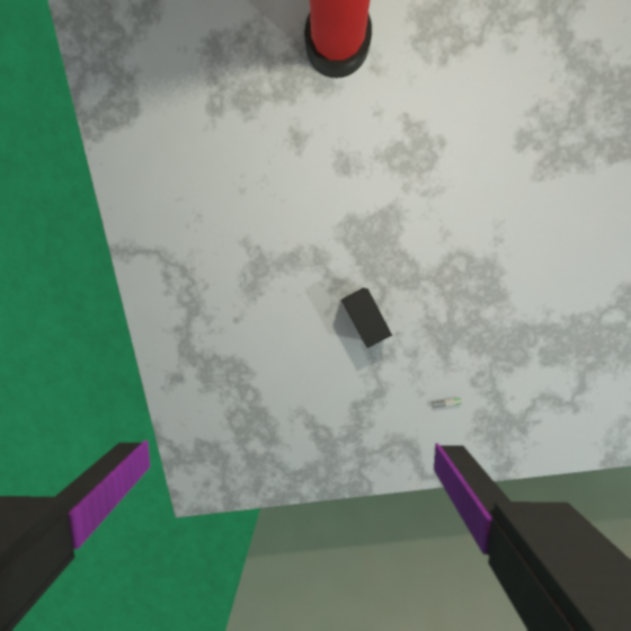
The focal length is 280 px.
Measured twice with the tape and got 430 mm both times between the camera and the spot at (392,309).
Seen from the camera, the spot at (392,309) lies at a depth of 430 mm.
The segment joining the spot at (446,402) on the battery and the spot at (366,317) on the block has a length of 200 mm.
